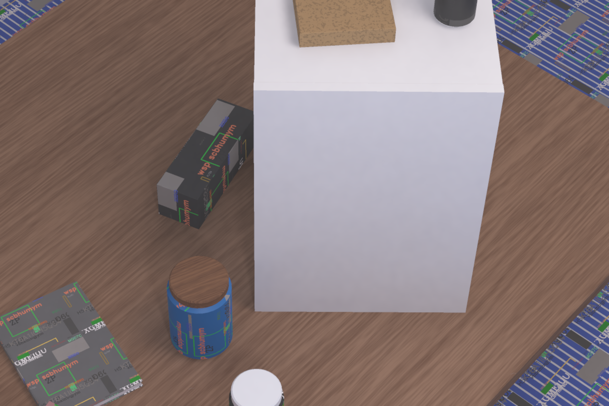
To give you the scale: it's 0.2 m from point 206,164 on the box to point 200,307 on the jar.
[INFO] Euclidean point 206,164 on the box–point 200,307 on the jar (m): 0.2
